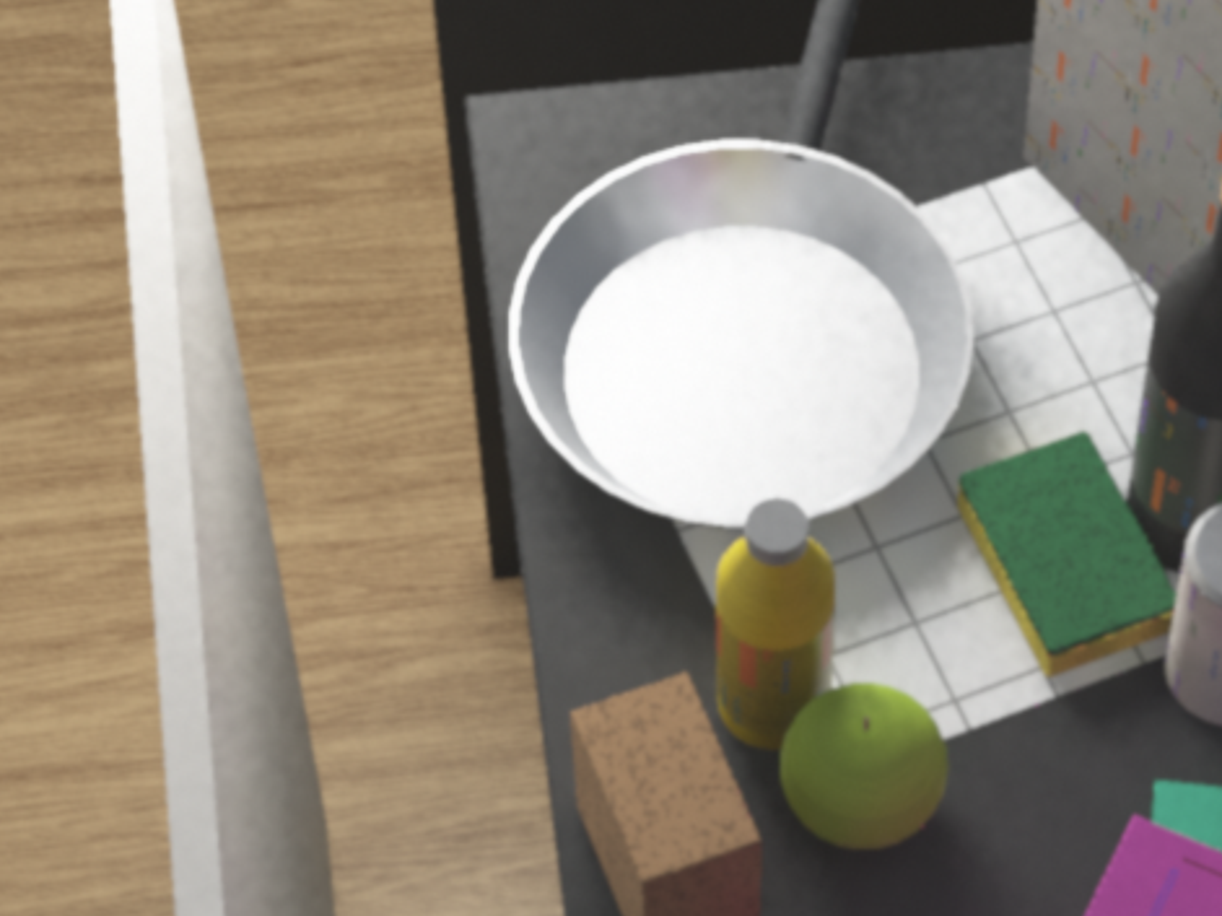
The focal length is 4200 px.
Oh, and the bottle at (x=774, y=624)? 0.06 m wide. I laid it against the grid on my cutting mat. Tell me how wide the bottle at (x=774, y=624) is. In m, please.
0.06 m
